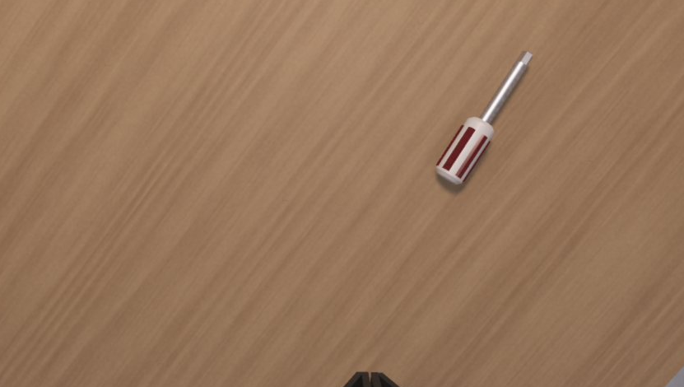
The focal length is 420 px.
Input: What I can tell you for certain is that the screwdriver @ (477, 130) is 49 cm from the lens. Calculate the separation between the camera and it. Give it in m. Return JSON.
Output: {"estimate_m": 0.49}
